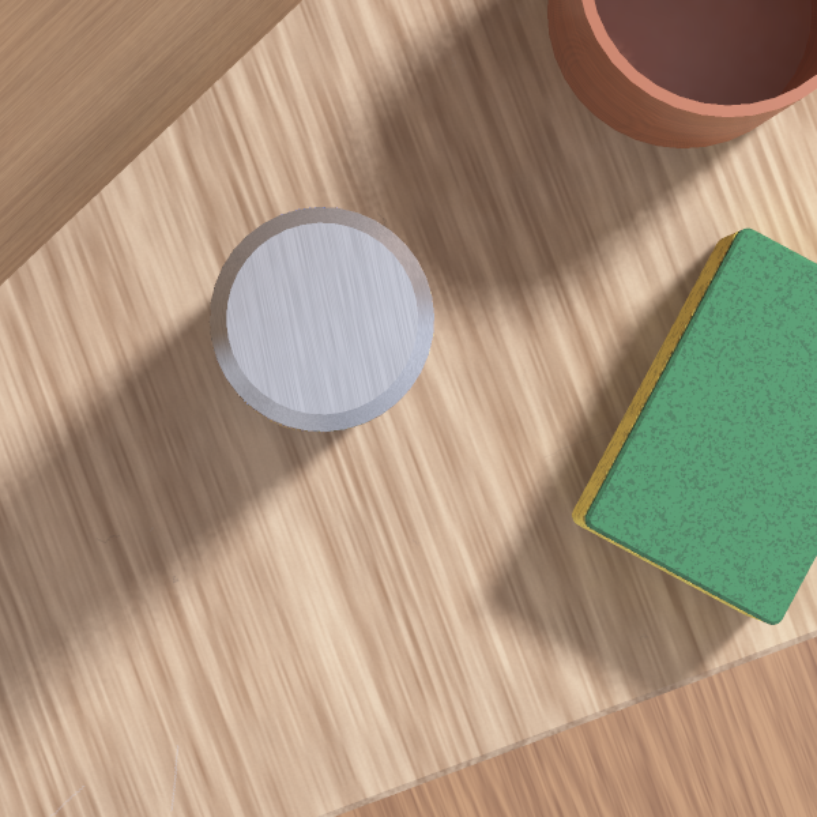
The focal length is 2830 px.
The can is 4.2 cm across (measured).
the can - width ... 4.2 cm
